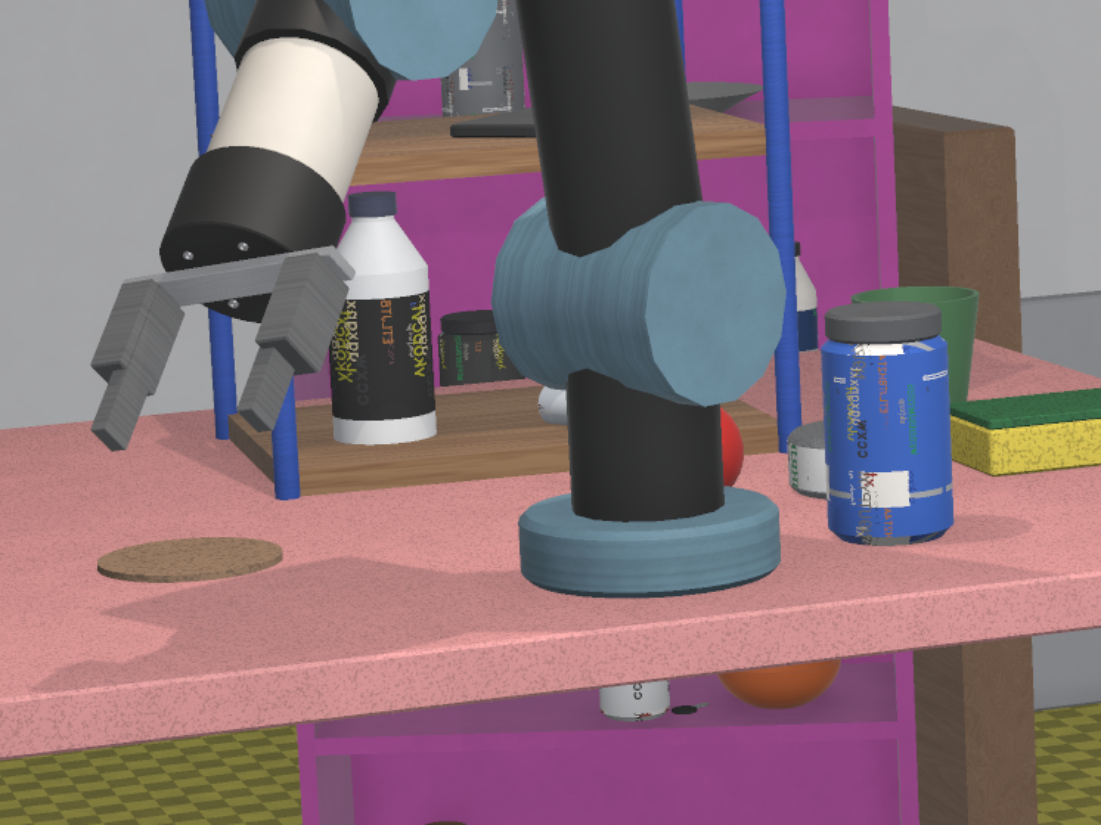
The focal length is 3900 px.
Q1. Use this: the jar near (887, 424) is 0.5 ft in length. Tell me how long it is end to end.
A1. 0.5 ft

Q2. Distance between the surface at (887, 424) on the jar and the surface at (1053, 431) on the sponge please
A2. 0.9 ft

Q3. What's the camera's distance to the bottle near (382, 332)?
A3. 9.1 ft

